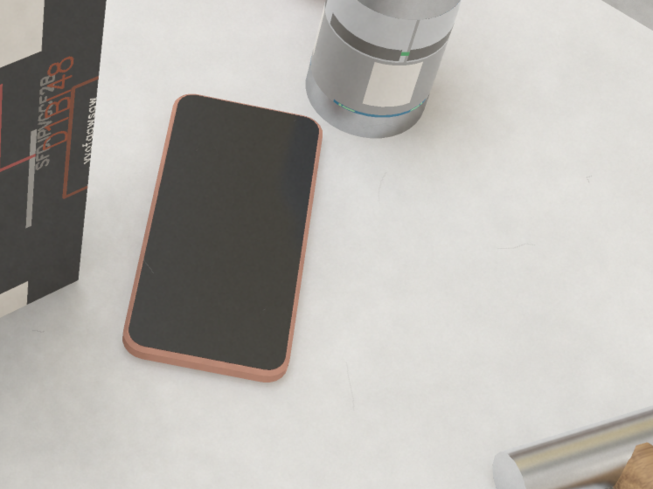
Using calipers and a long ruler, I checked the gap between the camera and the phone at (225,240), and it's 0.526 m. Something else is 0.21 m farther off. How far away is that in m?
0.736 m
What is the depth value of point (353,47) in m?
0.54 m
